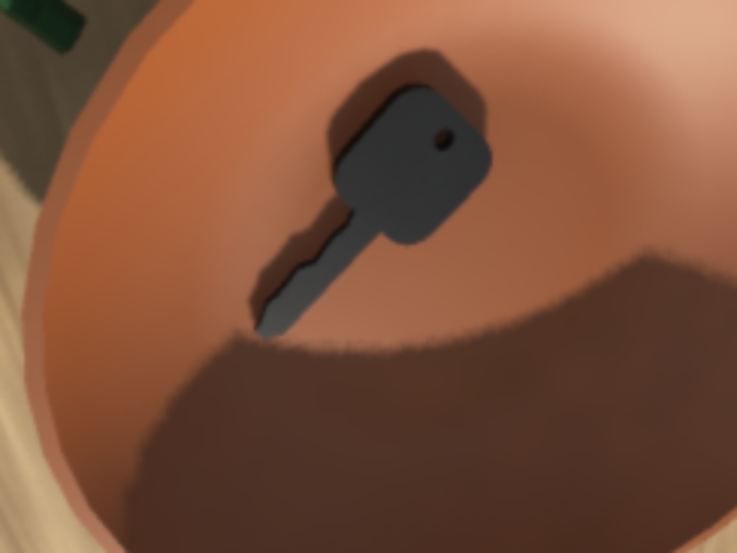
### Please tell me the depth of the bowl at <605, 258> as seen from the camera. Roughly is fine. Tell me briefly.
The bowl at <605, 258> sits about 18 cm away.

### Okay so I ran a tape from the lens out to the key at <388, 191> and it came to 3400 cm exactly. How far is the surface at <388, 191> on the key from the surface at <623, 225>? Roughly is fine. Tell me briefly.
roughly 5 cm

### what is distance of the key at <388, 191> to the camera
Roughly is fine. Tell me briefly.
That 3400 cm doesn't fit this picture. I'd estimate 15 cm.

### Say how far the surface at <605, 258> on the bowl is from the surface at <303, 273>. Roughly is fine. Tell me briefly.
~7 cm

